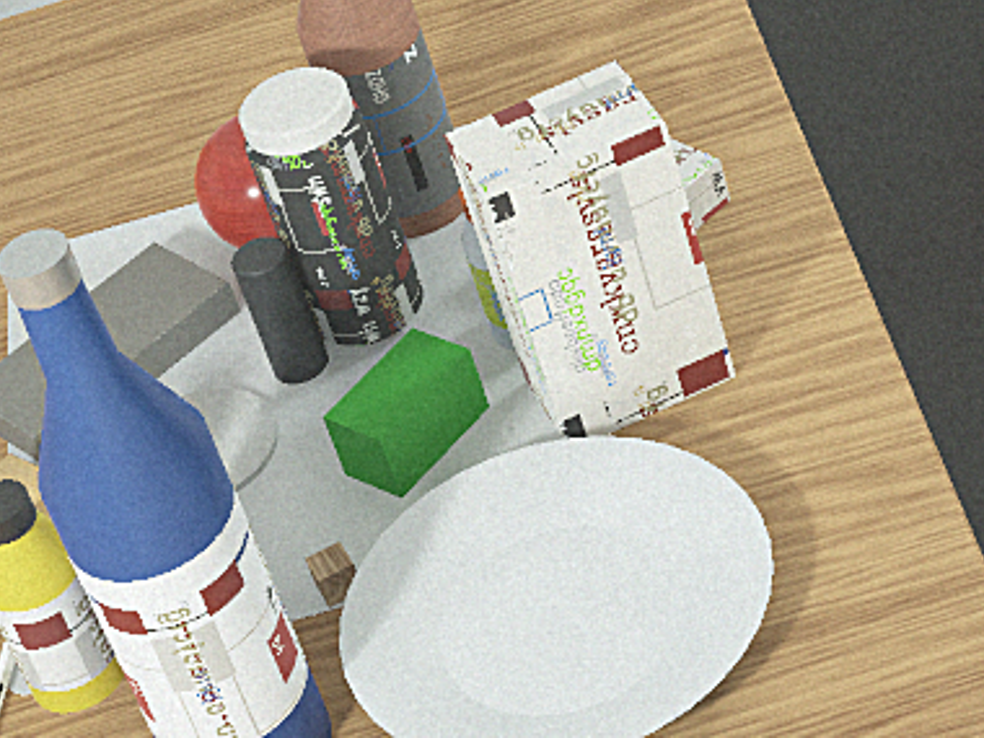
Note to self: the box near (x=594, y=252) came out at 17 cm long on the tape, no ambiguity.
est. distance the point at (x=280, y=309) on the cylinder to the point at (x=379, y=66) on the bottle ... 14 cm.
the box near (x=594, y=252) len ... 17 cm.
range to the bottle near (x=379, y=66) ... 158 cm.
